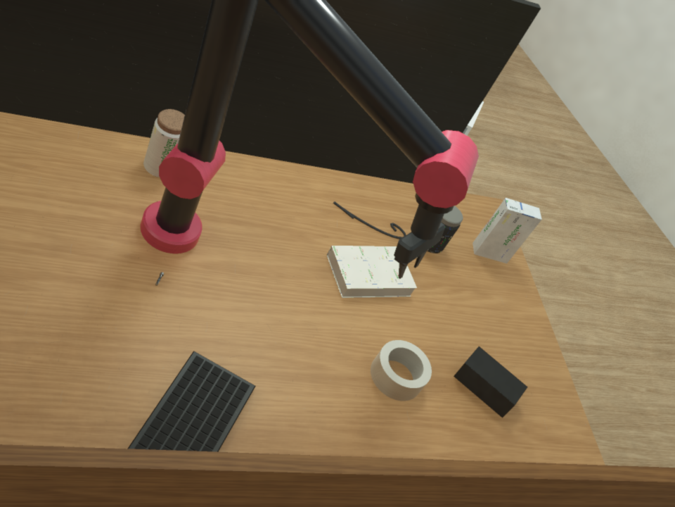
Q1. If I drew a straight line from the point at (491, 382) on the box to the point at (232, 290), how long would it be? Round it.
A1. 55 centimeters

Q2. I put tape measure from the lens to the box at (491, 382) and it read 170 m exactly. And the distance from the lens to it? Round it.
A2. It looks closer to 167 centimeters, so I'd double-check that 170 m.

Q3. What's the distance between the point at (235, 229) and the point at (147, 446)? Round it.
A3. 56 centimeters

